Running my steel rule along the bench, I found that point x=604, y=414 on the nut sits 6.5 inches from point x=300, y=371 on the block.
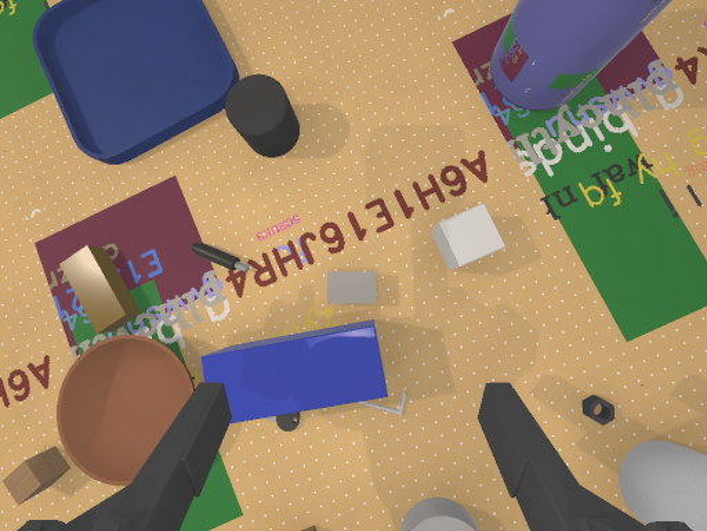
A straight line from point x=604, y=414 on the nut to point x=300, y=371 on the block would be 6.5 inches long.
